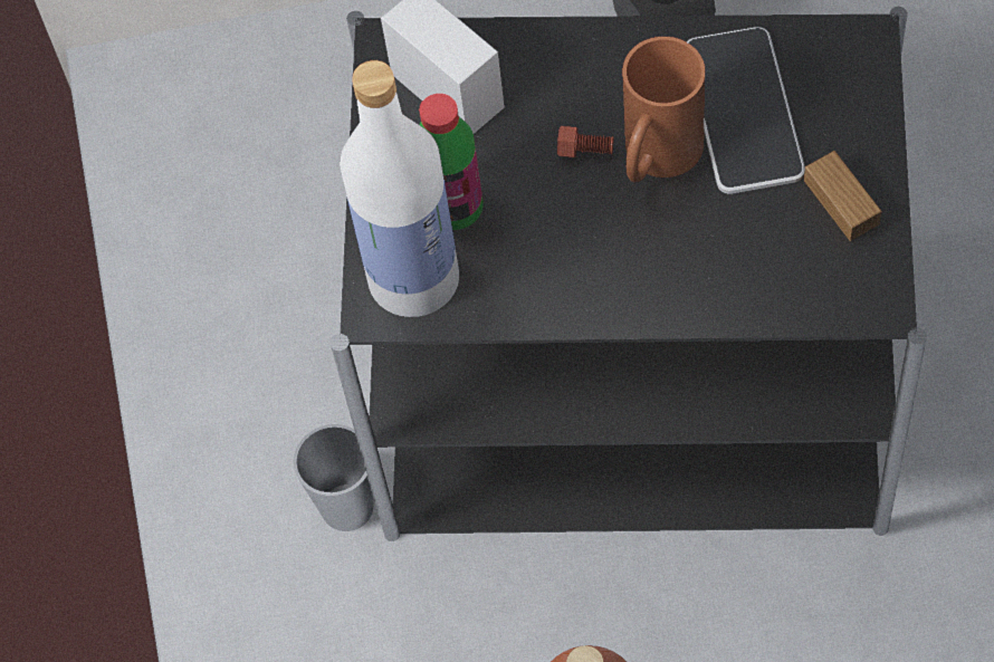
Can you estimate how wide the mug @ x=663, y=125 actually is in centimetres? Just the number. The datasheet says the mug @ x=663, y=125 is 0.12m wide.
12
